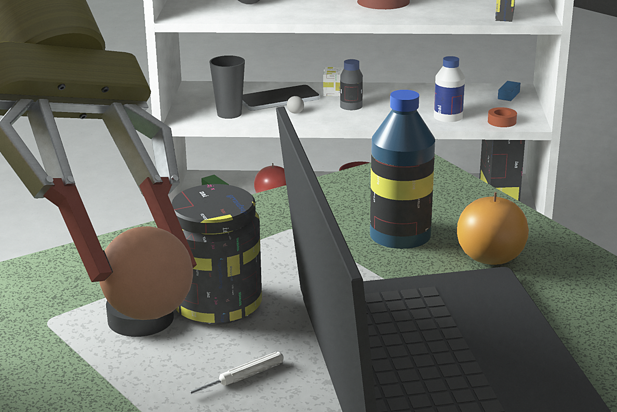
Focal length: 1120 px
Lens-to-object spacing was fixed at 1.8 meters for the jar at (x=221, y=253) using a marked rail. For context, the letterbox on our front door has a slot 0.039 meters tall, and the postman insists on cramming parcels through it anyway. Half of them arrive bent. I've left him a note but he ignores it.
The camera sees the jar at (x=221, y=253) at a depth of 1.8 meters.
